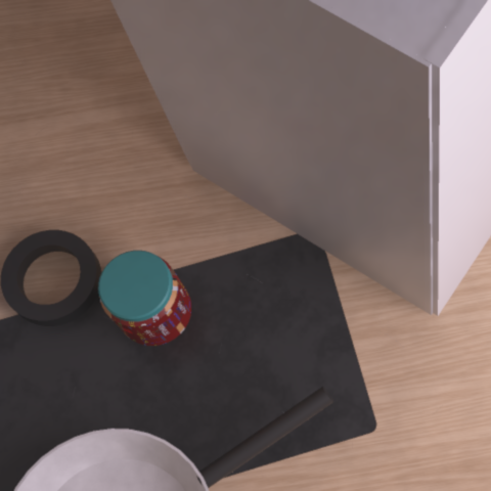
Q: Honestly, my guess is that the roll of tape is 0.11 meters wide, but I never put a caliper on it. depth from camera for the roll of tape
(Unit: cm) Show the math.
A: Actual size ≈ 11.4 cm
Opposite edges: (16, 312), (85, 243)
Size in the image = sqrt((85 - 16)^2 + (312 - 243)^2) = 98 px
Focal length ≈ 1170 px
Distance from the camera = focal length * actual size / size in the image = 1170 * 11.4 / 98 = 136.1 cm
